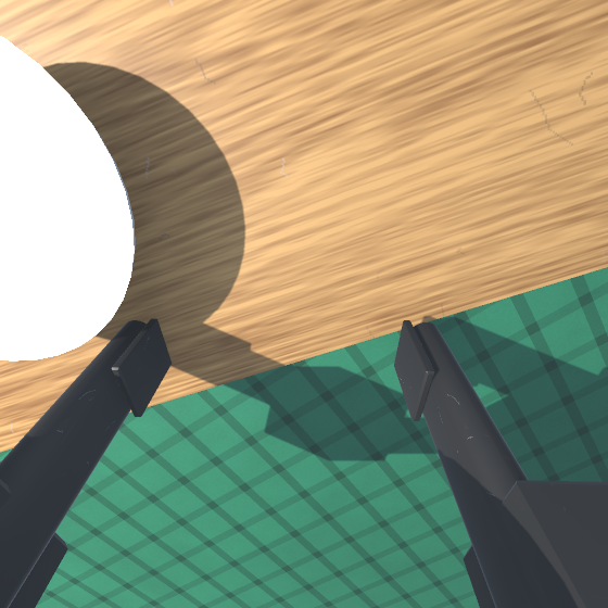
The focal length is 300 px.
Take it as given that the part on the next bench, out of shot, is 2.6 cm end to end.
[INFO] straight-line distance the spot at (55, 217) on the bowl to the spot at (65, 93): 3.9 cm
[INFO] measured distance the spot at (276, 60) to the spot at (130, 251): 6.2 cm
